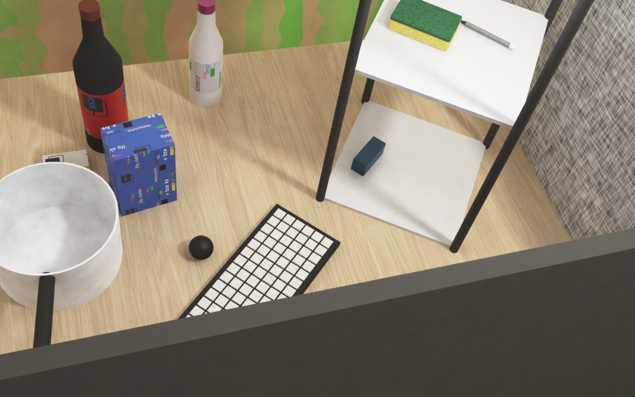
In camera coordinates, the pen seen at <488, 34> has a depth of 1.13 metres.
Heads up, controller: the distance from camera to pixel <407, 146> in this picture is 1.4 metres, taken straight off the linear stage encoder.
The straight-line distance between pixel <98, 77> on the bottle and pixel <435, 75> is 0.52 metres.
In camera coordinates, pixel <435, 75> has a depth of 1.07 metres.
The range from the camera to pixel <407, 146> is 1.4 metres.
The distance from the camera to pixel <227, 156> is 1.34 metres.
